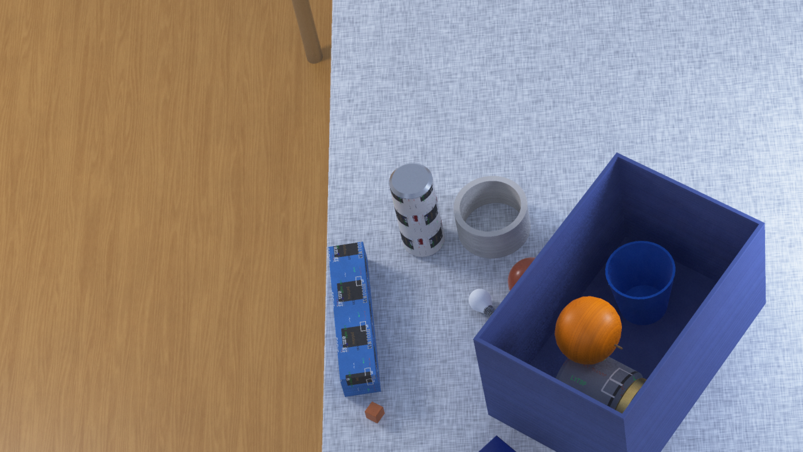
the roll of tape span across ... 0.09 m.
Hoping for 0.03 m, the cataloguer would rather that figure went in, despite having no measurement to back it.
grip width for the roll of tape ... 0.09 m.
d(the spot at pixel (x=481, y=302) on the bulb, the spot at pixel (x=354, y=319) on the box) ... 0.16 m.
